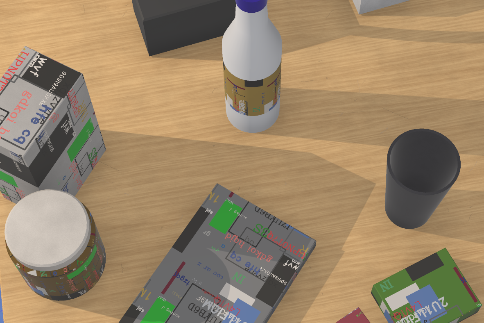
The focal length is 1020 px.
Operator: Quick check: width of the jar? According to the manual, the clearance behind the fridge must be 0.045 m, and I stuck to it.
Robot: About 0.084 m across.
